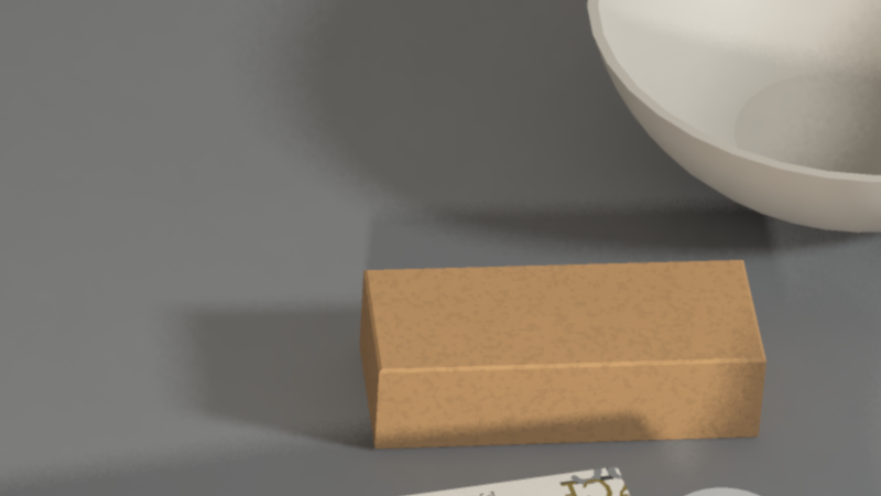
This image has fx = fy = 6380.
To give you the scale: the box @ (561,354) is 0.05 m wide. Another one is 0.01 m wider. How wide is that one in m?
0.06
